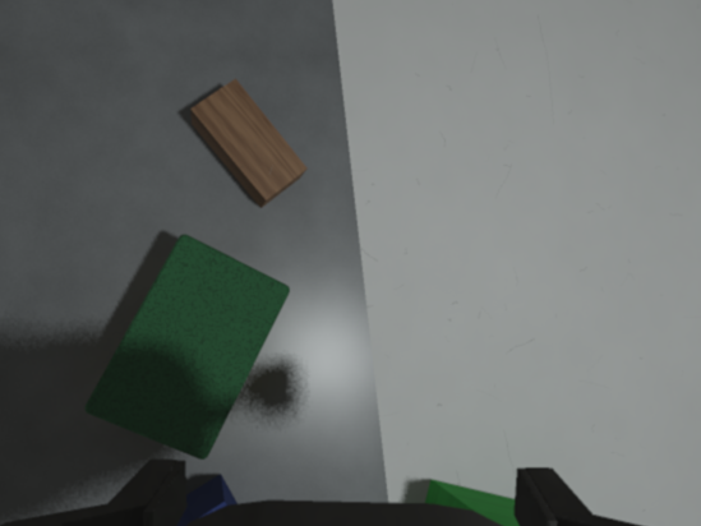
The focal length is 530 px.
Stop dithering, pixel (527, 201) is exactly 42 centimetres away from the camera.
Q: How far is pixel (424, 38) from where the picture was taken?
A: around 40.7 centimetres
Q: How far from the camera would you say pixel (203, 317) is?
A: around 30.3 centimetres
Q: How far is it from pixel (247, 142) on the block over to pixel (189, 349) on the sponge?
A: around 13.2 centimetres
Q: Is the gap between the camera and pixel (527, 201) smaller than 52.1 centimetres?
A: yes
